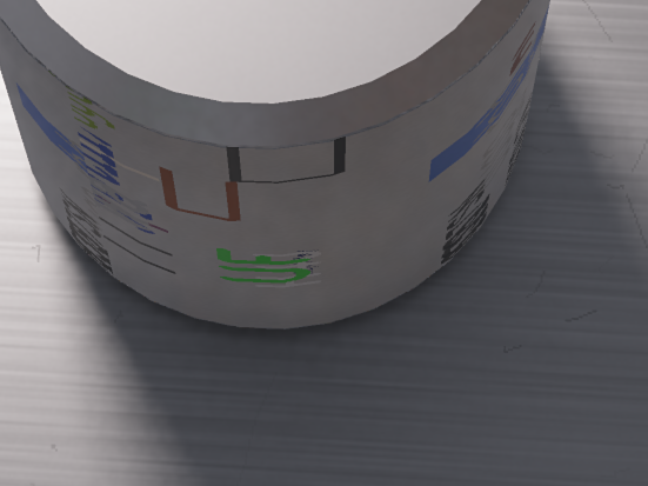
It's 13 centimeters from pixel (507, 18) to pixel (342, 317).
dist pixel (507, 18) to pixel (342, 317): 13 centimeters
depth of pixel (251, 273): 63 centimeters
